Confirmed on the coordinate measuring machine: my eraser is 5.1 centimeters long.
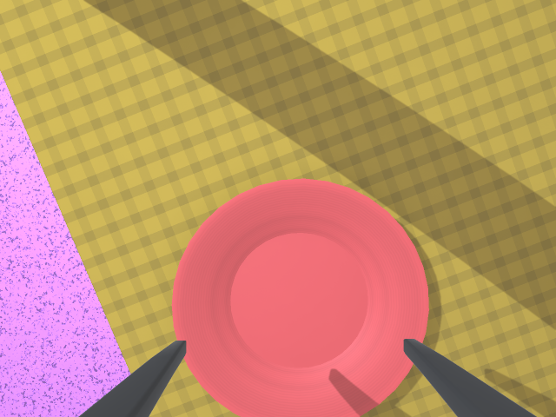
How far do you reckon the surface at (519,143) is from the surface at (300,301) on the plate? 19.5 centimeters
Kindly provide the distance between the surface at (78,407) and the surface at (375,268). 124.8 centimeters
